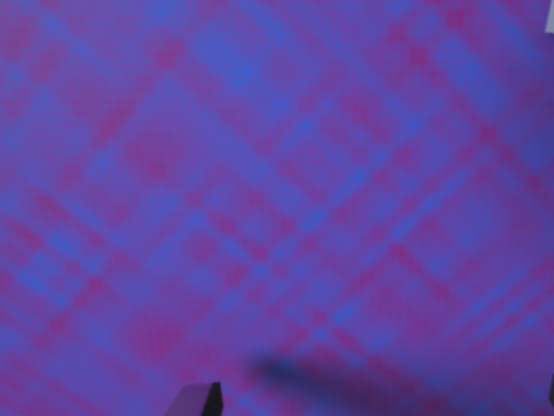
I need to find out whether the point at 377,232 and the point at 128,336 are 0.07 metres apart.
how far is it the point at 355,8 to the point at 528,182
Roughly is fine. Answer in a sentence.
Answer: Measured point to point, the point at 355,8 and the point at 528,182 are 0.05 metres apart.
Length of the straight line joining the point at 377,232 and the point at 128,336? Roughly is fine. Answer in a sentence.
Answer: The point at 377,232 and the point at 128,336 are 0.06 metres apart.
